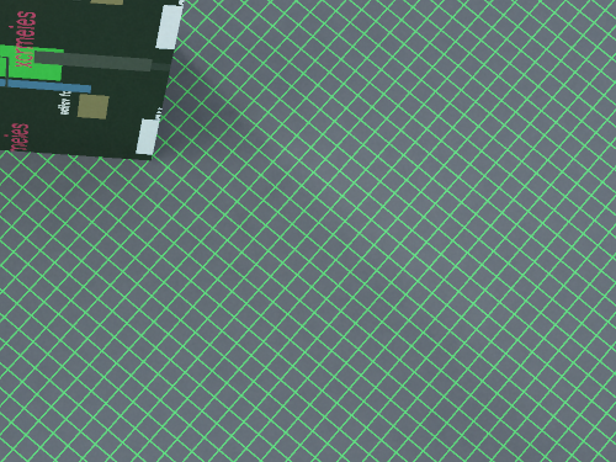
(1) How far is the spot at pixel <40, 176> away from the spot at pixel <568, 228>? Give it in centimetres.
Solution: 24
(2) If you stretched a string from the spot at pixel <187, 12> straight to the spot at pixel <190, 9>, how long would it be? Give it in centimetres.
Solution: 0.2
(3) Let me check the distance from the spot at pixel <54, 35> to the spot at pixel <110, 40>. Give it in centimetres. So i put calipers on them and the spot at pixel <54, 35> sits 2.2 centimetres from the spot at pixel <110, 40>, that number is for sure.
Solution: 2.2
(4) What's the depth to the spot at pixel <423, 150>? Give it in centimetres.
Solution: 114.9
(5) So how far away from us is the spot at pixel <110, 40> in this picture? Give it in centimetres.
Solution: 100
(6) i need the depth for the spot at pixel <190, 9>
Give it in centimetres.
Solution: 115.6
